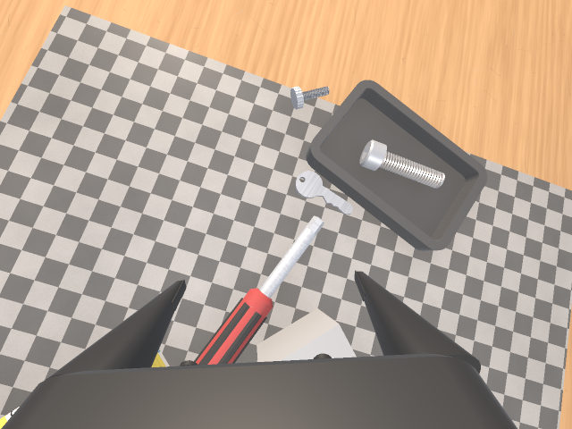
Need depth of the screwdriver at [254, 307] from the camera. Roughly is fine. 16 cm
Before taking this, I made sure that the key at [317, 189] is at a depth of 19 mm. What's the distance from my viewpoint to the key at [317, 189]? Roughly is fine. I think there's been a mix-up: it looks like 19 cm, not 19 mm.
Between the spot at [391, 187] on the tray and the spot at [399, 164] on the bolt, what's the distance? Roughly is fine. 2 cm
